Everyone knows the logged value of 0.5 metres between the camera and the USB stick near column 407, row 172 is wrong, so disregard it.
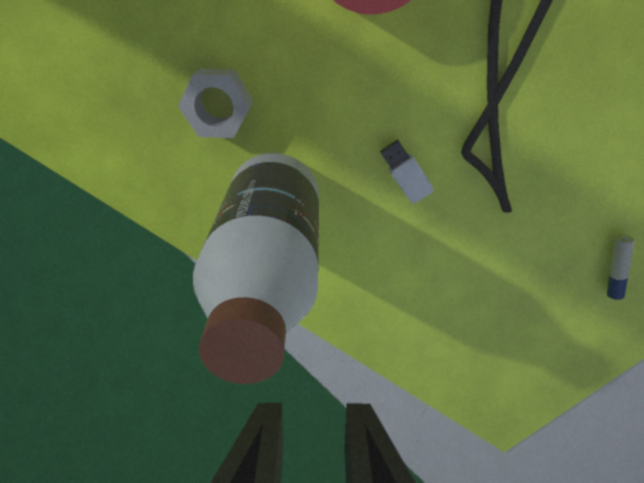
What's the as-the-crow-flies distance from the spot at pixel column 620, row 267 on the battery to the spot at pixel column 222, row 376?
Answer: approx. 0.262 metres
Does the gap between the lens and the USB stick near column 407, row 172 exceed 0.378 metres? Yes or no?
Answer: no
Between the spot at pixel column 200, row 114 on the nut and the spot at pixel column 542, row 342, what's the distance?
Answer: approx. 0.28 metres
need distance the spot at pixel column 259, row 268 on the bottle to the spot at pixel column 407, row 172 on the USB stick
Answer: approx. 0.125 metres
